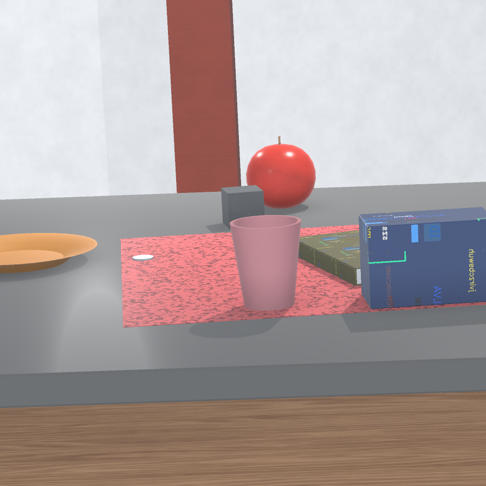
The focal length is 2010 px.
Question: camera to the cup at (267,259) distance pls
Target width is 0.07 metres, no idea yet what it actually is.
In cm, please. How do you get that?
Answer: Real size: about 5.6 cm
Opposite edges: (237, 263), (297, 263)
Size in the image = 297 - 237 = 60 px
Distance from the camera = focal length * real size / size in the image = 2010 * 5.6 / 60 = 187.6 cm
